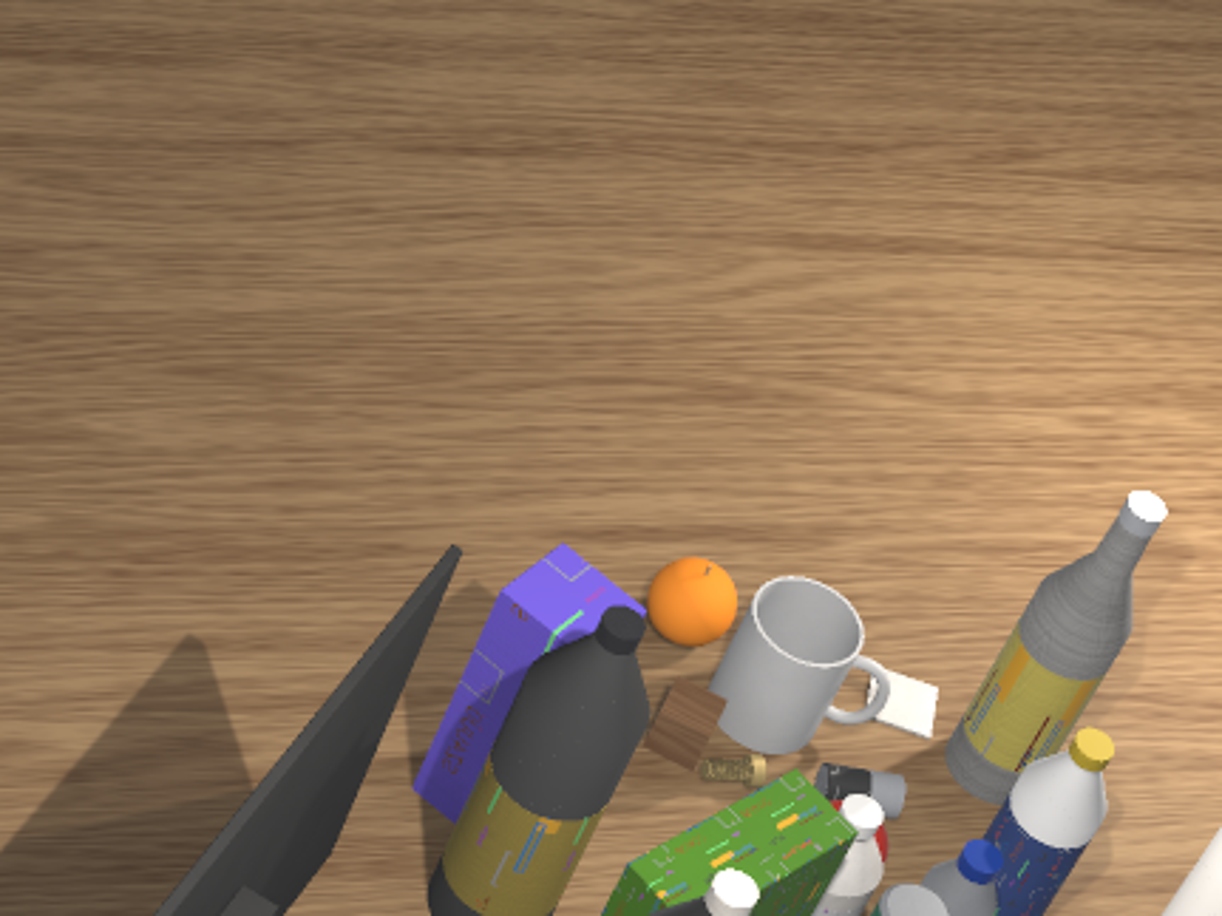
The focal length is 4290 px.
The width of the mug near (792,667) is 0.12 m.
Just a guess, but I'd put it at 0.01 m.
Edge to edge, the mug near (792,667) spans 0.12 m.
